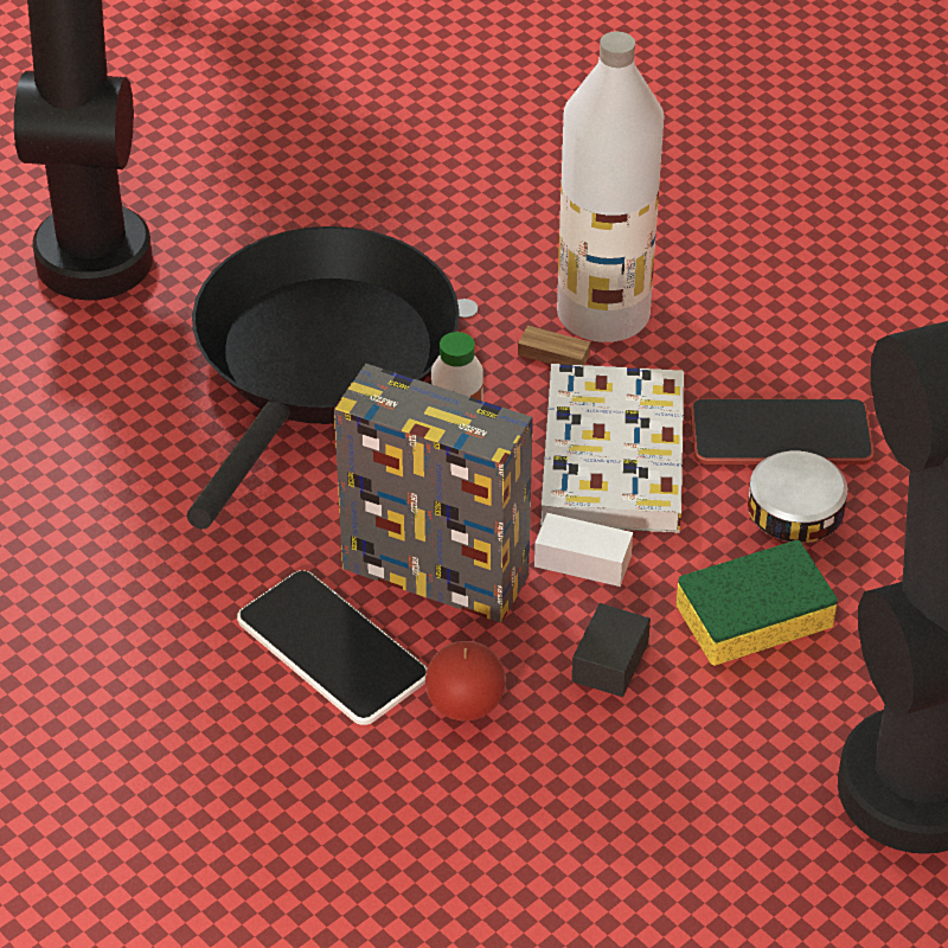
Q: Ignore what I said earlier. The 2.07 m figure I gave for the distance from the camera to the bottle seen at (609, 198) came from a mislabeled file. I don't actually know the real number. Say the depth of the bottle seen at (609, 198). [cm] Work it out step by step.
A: Real size ≈ 8.6 cm
Endpoints: (561, 185), (658, 188)
Size in the image = √((658 - 561)² + (188 - 185)²) = 97 px
Focal length ≈ 2560 px
Distance = focal length × real size / size in the image = 2560 × 8.6 / 97 = 227.0 cm
